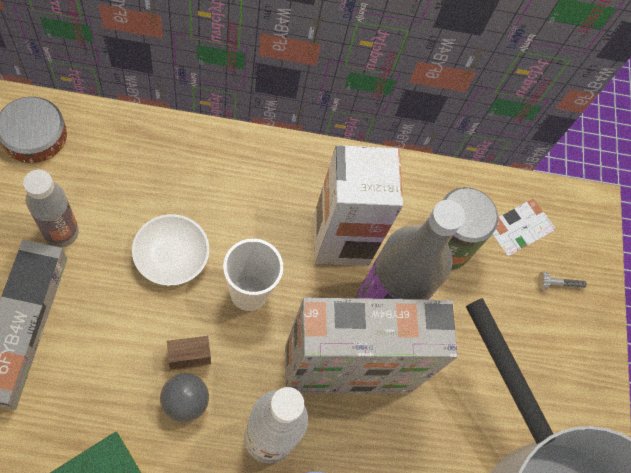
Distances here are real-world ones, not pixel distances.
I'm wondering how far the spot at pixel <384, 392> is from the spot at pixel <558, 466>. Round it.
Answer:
0.23 m.
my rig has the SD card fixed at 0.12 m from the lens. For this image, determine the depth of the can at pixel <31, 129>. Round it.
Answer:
0.97 m.
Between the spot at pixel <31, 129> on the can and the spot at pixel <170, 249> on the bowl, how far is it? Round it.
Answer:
0.24 m.
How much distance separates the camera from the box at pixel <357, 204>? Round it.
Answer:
0.82 m.
